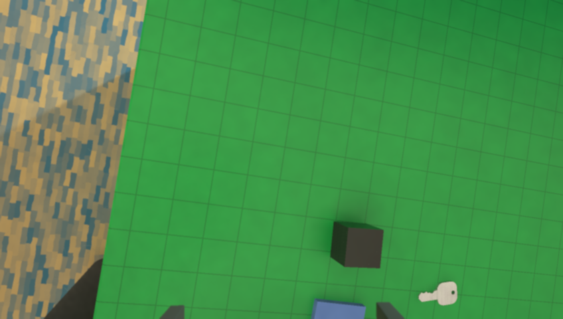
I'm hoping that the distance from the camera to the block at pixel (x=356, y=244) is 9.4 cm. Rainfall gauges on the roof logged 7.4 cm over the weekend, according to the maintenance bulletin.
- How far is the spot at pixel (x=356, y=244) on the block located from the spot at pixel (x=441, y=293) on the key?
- 11.9 cm
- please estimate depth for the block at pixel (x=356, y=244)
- 30.2 cm
